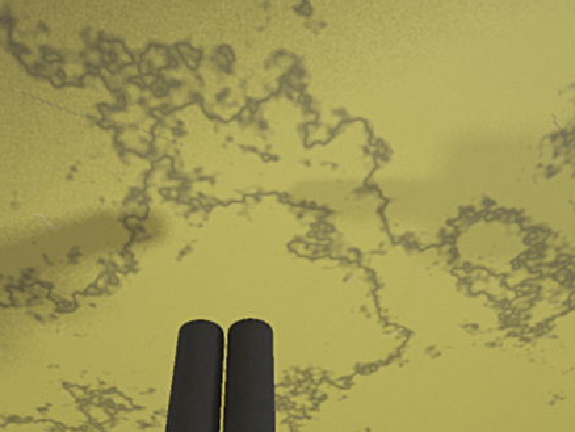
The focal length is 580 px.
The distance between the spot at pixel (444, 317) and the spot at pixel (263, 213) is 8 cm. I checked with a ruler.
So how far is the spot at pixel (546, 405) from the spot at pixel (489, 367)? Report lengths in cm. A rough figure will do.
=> 4 cm.
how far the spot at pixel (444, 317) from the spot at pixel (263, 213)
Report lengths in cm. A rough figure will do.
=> 8 cm.
